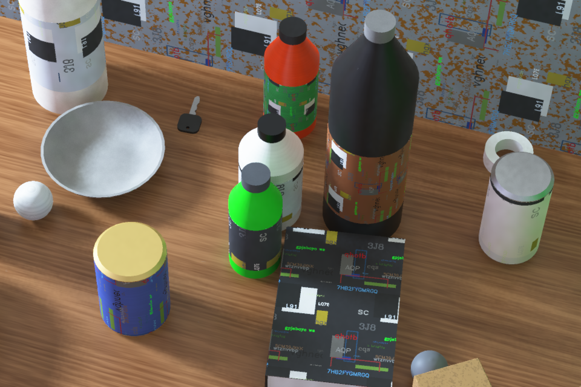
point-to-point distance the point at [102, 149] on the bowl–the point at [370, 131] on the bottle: 1.2 ft.
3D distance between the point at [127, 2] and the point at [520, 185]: 2.4 ft.
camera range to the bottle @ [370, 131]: 5.5 ft.
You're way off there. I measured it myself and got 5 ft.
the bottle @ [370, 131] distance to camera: 5 ft.
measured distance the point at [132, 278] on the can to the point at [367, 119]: 0.8 ft.
